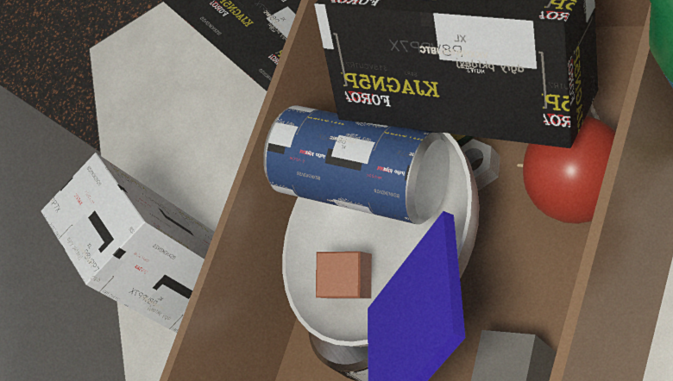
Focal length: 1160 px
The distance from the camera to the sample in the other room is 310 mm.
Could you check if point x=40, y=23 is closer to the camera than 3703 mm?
Yep
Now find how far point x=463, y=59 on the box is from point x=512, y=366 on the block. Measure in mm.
208
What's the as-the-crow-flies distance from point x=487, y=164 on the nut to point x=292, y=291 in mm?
178
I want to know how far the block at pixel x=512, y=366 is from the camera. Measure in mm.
778
